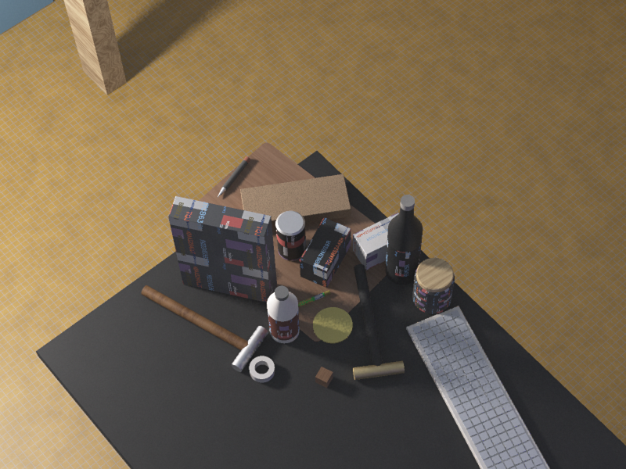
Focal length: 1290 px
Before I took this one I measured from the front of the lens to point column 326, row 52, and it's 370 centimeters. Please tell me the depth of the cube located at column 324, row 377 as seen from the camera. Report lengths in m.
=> 2.37 m.
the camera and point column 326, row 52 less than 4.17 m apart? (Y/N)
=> Y
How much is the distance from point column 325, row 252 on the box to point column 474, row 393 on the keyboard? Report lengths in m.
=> I get 0.39 m.
